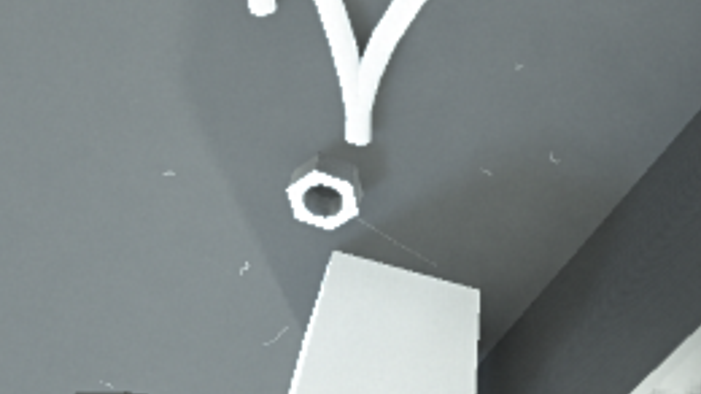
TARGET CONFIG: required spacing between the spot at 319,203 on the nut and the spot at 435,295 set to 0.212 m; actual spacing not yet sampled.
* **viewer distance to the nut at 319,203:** 0.276 m
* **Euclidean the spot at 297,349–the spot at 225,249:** 0.05 m
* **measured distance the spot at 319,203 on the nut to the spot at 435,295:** 0.049 m
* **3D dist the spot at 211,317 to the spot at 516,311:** 0.106 m
